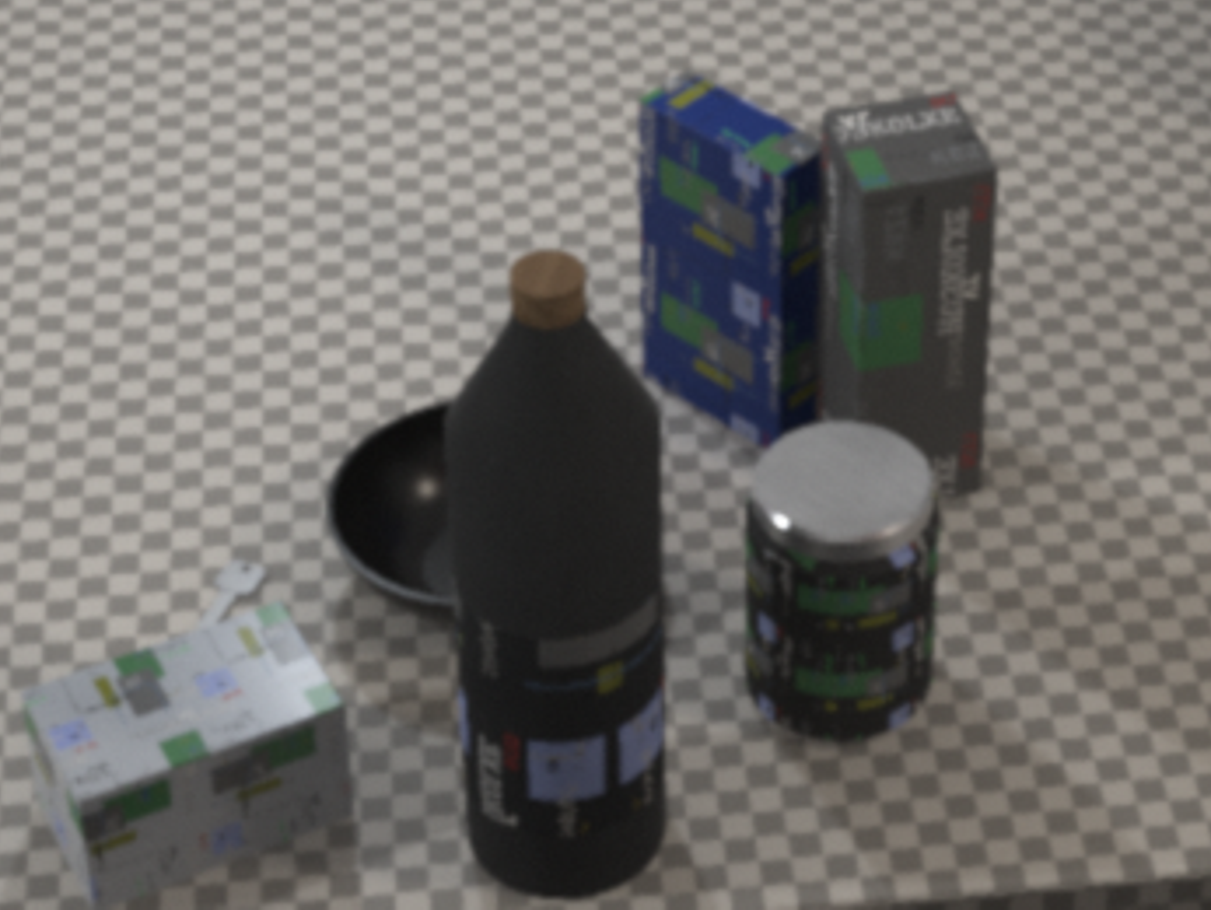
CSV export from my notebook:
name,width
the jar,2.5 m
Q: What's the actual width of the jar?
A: That 2.5 m doesn't fit this picture. I'd estimate 0.08 m.
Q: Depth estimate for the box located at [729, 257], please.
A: 1.77 m.
